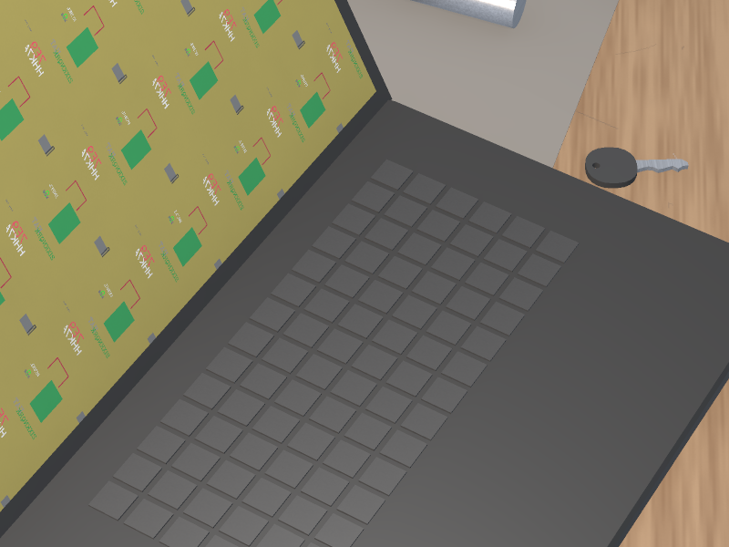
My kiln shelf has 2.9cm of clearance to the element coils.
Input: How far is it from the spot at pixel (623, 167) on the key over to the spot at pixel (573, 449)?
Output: roughly 20.1cm
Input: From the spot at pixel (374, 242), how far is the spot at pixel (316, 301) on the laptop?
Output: roughly 5cm
